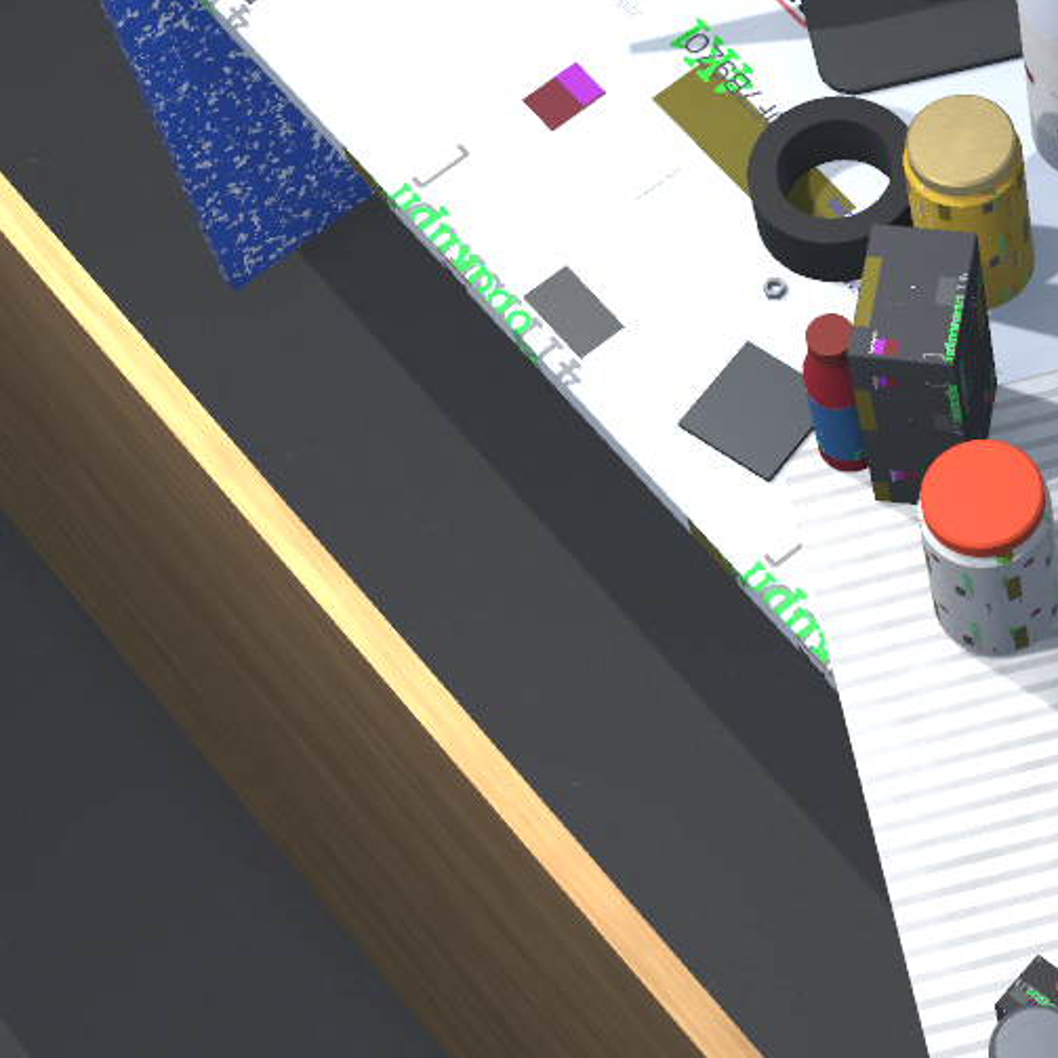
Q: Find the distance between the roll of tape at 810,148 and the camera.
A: 2.67 m
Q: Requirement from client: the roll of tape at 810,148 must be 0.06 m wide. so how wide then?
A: 0.1 m
